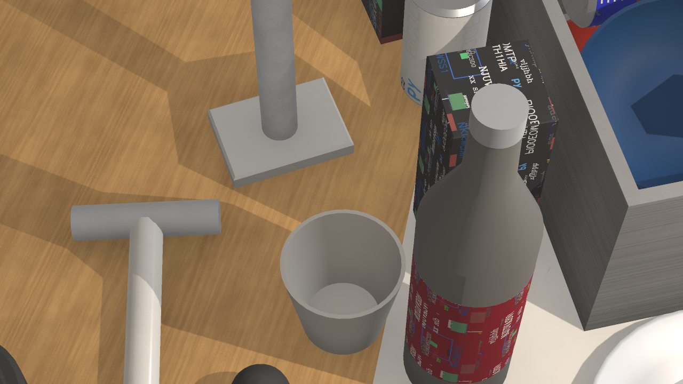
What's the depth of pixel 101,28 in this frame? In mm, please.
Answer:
1078 millimetres
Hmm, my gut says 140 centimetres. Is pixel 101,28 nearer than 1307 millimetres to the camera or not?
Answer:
yes
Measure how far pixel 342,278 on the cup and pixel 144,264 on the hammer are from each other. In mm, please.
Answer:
145 millimetres
